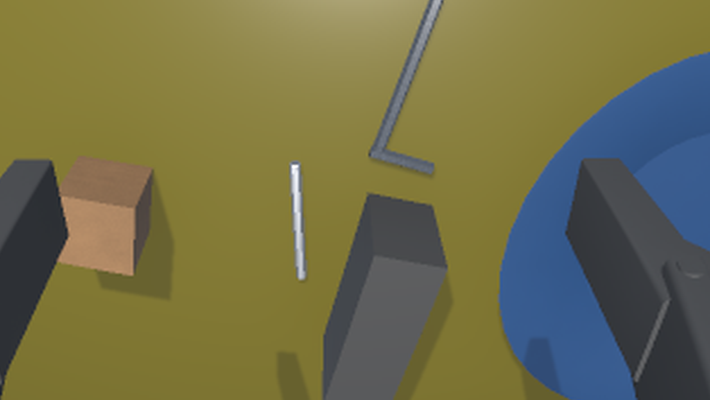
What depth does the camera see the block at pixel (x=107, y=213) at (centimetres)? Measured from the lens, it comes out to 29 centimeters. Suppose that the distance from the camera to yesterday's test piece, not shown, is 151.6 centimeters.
29 centimeters
